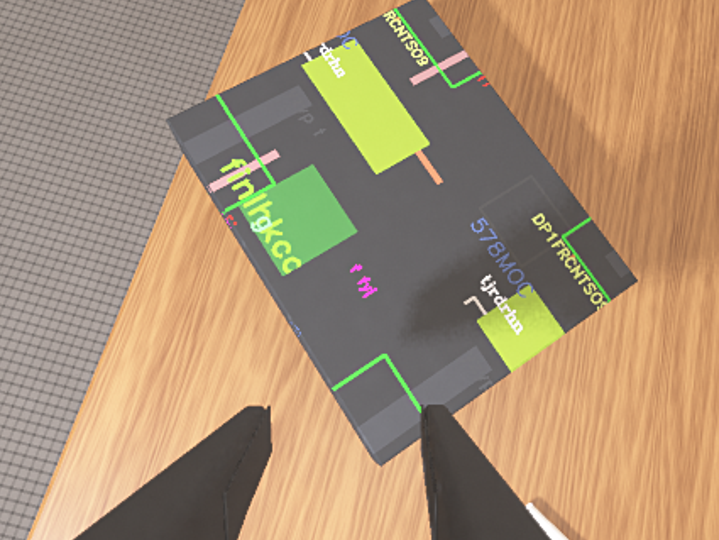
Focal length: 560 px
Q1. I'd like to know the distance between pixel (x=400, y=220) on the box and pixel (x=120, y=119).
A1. Pixel (x=400, y=220) on the box and pixel (x=120, y=119) are 34 in apart.

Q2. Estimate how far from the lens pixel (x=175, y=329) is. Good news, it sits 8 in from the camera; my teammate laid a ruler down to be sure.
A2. Pixel (x=175, y=329) is at a depth of 8 in.

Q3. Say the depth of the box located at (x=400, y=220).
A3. The box located at (x=400, y=220) has a depth from the camera of 8 in.

